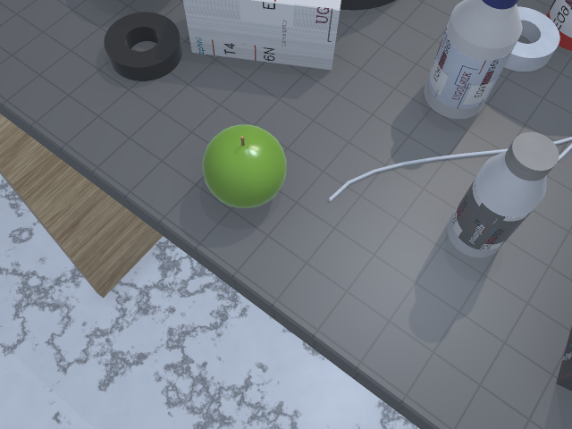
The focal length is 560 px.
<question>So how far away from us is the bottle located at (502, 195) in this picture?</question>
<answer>38.4 centimeters</answer>
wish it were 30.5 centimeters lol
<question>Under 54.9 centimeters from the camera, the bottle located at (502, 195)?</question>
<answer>yes</answer>
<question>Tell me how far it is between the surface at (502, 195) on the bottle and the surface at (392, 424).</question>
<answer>87.5 centimeters</answer>
